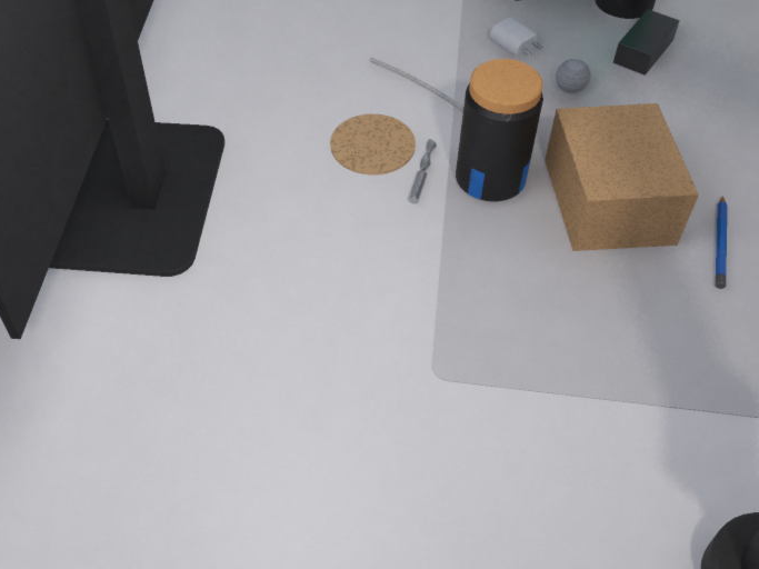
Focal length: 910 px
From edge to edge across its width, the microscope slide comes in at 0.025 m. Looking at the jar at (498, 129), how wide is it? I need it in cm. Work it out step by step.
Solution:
Distance from the camera: about 90.4 cm
Edge pixels: (463, 122), (535, 137)
Apparent size = sqrt((535 - 463)^2 + (137 - 122)^2) = 74 px
Real size = distance from the camera * apparent size / focal length = 90.4 * 74 / 910 = 7.4 cm
